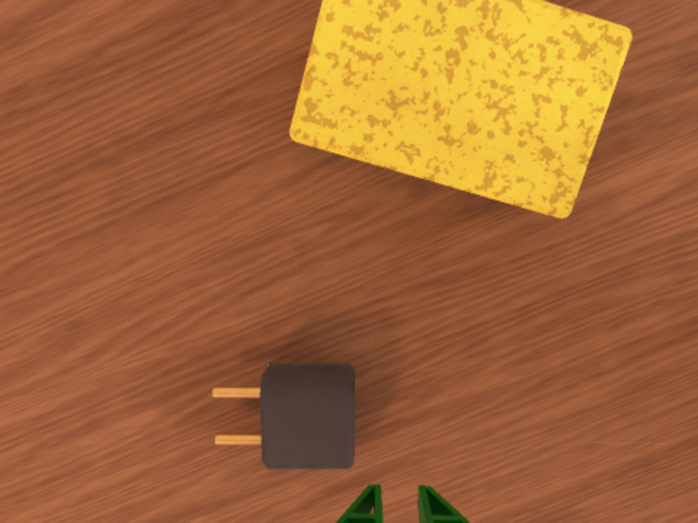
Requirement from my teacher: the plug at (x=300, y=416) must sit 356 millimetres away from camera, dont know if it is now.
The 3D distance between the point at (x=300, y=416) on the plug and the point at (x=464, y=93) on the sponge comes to 123 millimetres.
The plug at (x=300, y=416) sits 202 millimetres from the camera.
